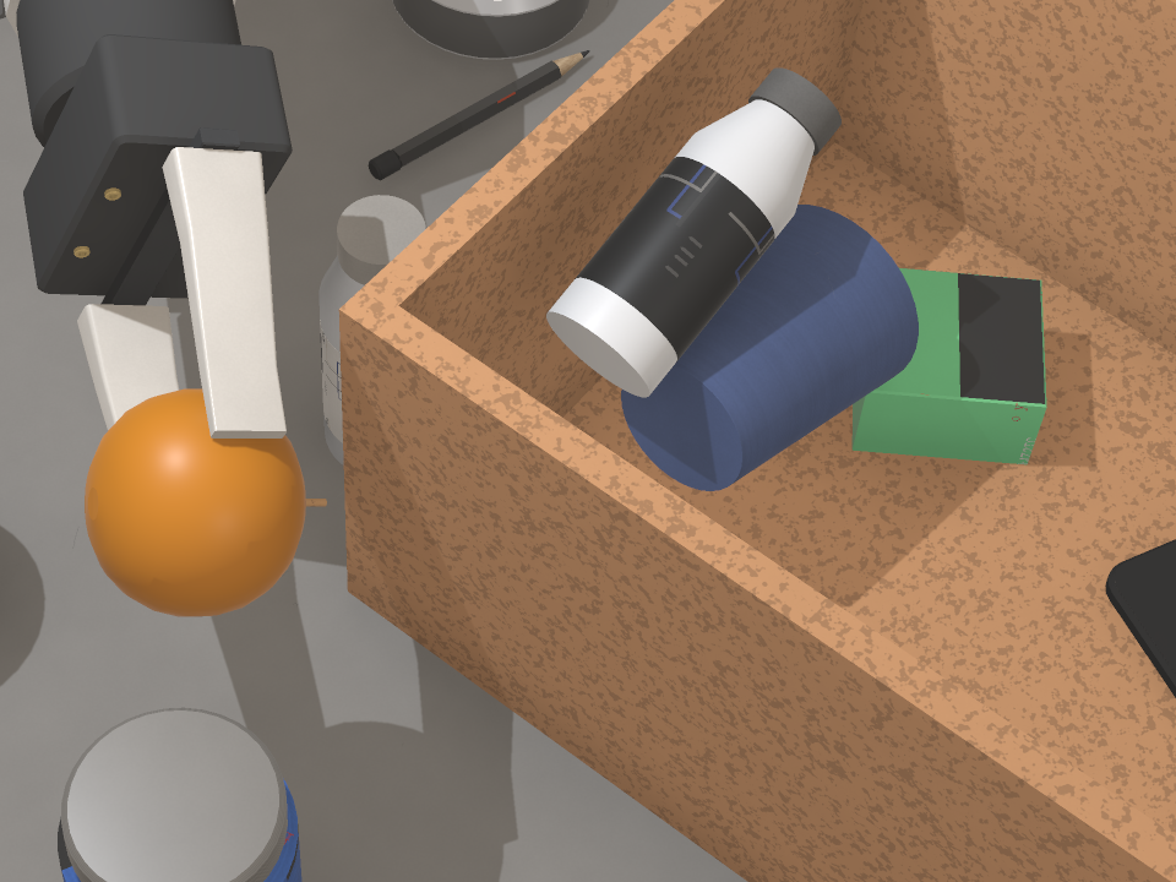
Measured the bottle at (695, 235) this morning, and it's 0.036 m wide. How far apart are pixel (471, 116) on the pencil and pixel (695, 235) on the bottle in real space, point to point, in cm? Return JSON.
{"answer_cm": 19.8}
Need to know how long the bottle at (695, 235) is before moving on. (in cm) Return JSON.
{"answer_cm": 10.2}
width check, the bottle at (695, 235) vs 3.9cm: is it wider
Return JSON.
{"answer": false}
